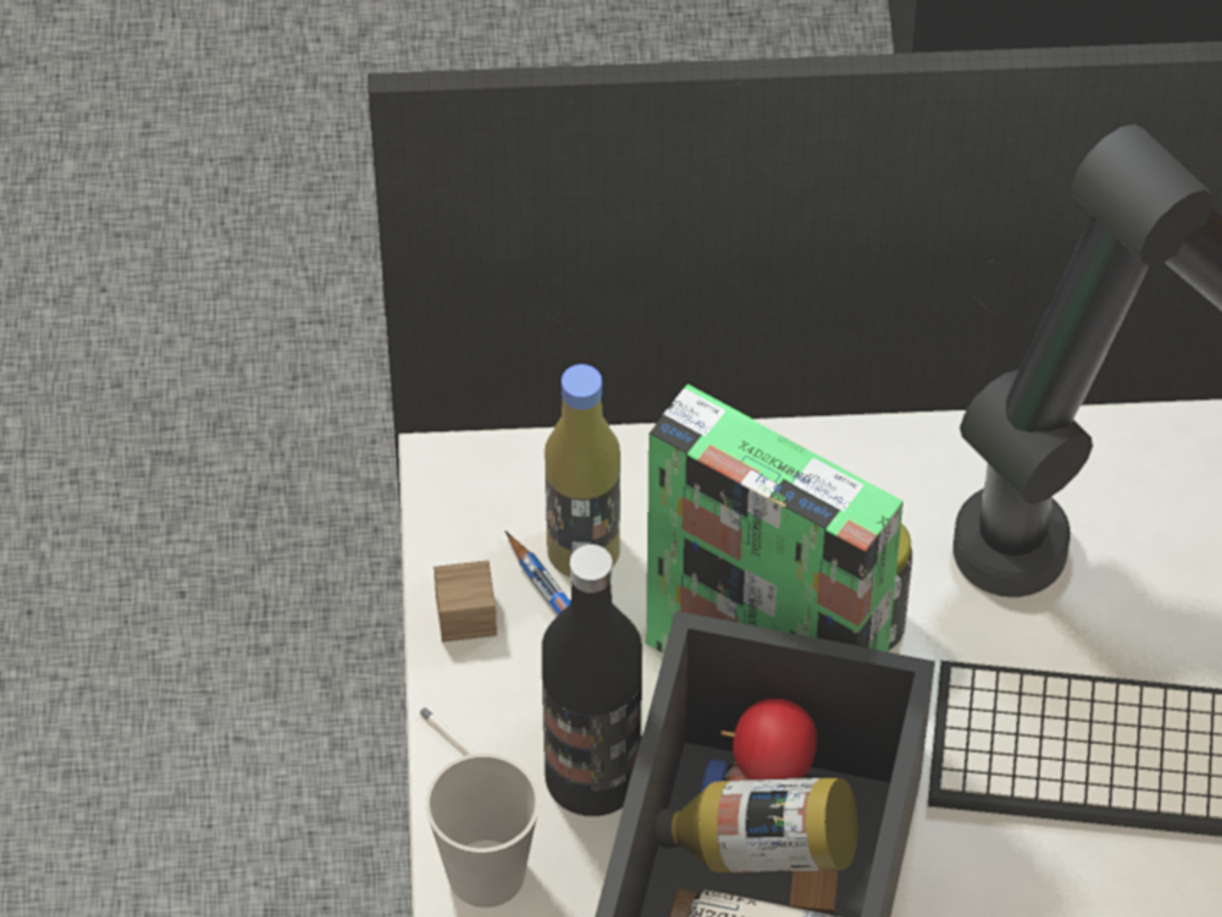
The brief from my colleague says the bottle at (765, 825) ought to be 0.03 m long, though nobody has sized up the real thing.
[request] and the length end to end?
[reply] about 0.15 m
